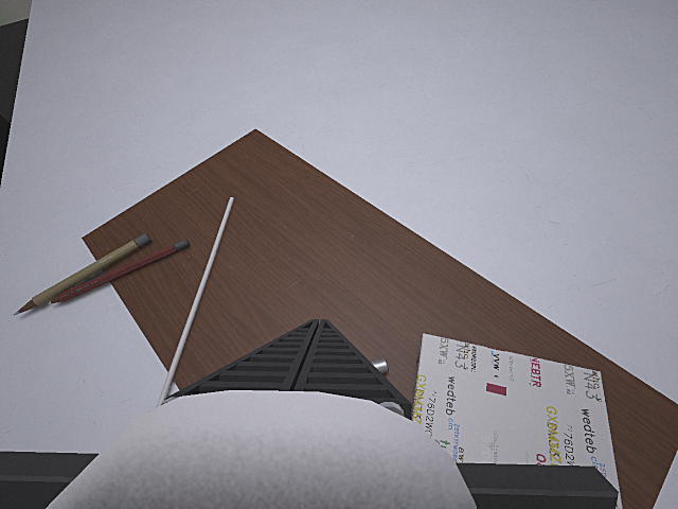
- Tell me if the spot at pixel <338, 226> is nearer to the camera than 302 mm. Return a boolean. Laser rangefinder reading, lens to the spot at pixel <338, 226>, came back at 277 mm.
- True
